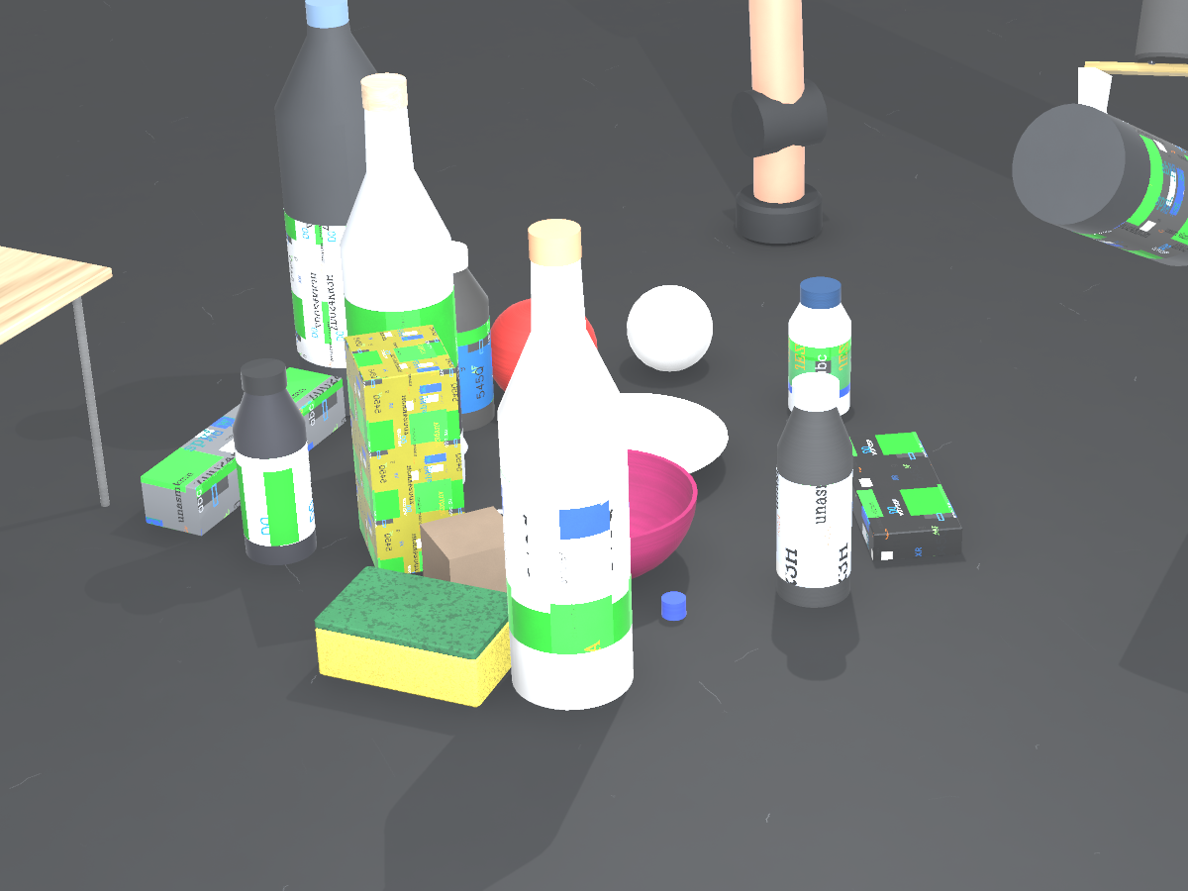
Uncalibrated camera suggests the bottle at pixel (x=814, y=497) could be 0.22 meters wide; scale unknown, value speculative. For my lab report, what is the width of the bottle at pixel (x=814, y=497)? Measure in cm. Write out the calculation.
Distance ≈ 157.8 cm
Opposite edges: (776, 489), (851, 490)
Apparent span = sqrt((851 - 776)^2 + (490 - 489)^2) = 75 px
Focal length ≈ 2470 px
Real span = distance * apparent span / focal length = 157.8 * 75 / 2470 = 4.8 cm
